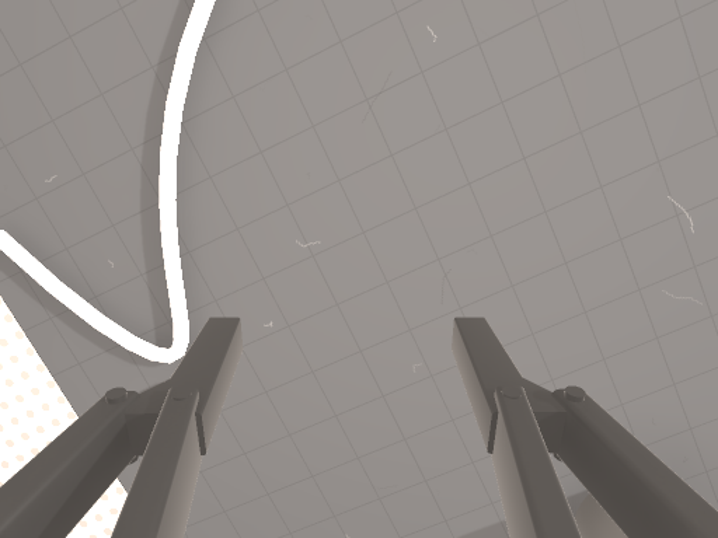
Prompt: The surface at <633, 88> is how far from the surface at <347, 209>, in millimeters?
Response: About 124 mm apart.

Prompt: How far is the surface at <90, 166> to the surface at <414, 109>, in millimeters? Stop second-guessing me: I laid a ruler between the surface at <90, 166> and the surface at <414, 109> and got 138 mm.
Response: Straight line: 138 mm.

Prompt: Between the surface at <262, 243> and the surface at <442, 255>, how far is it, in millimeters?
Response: I get 78 mm.

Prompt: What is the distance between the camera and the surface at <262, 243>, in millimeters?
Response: 226 mm.

